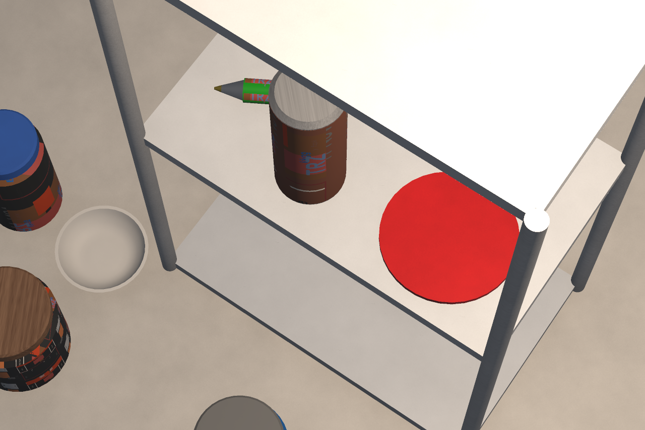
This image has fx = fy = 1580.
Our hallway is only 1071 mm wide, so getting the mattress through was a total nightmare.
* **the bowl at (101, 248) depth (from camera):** 1441 mm
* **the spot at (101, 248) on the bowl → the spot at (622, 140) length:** 495 mm
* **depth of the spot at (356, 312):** 1408 mm
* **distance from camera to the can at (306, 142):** 1059 mm
